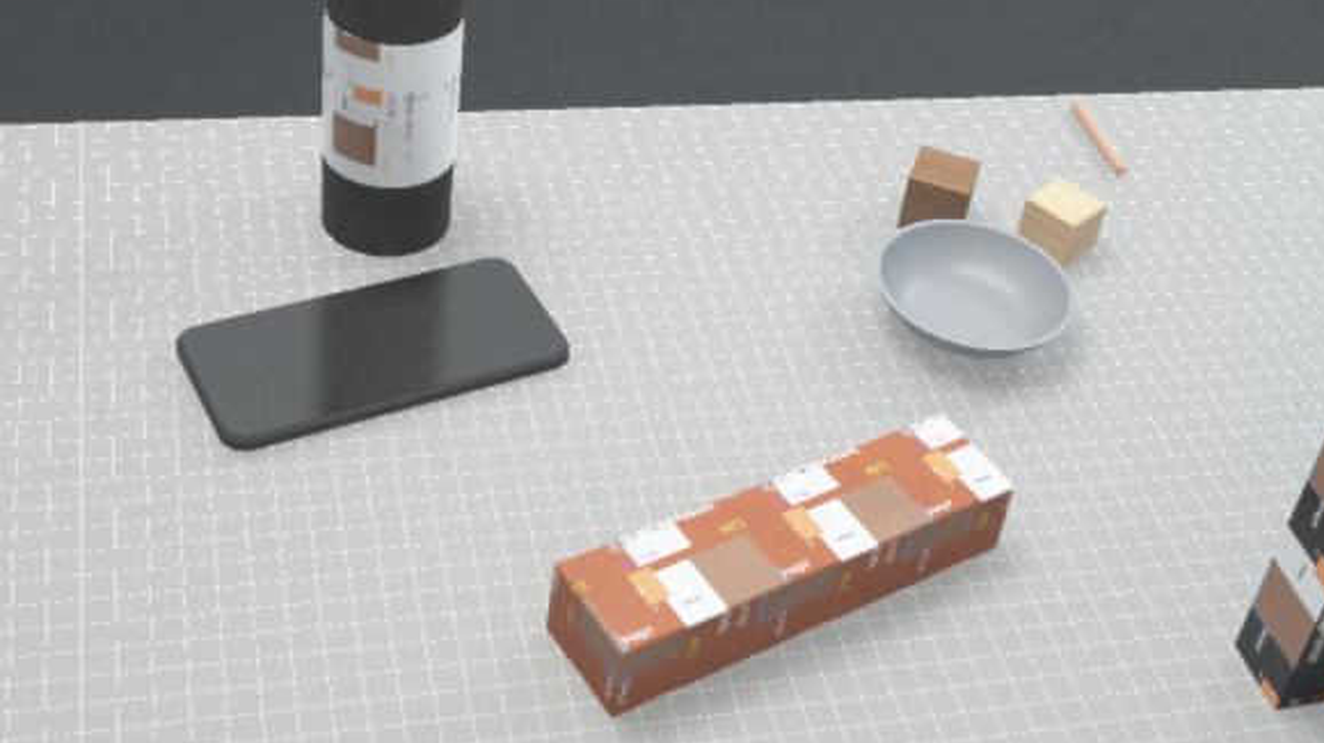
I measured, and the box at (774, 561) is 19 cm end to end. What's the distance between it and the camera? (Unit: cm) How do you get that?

Physical size = 19.0 cm (as stated)
Endpoints: (564, 650), (986, 462)
Apparent size = sqrt((986 - 564)^2 + (650 - 462)^2) = 462 px
Focal length ≈ 1960 px
Depth = focal length * physical size / apparent size = 1960 * 19.0 / 462 = 80.6 cm
